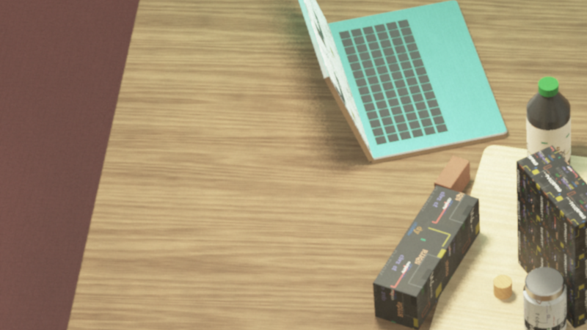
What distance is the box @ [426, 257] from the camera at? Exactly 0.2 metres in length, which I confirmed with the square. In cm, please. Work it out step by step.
Real size = 20.0 cm (your figure)
Edges: (387, 320), (465, 194)
Apparent size = √((465 - 387)² + (320 - 194)²) = 148 px
Focal length ≈ 3030 px
Distance from the camera = focal length × real size / apparent size = 3030 × 20.0 / 148 = 409.5 cm
